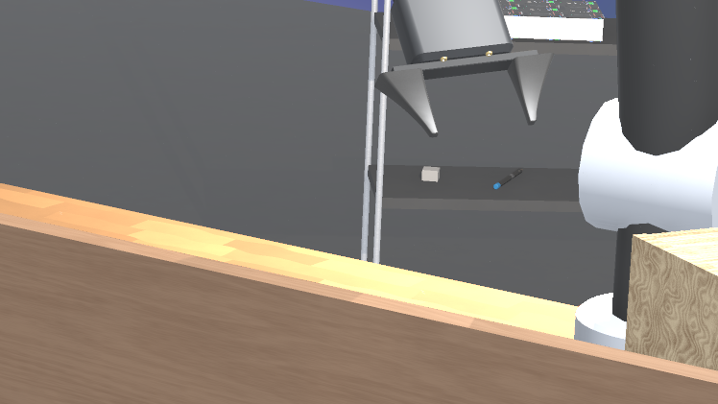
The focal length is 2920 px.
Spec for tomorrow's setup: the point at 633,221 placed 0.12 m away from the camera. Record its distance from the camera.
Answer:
2.32 m
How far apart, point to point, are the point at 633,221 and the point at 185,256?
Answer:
0.64 m
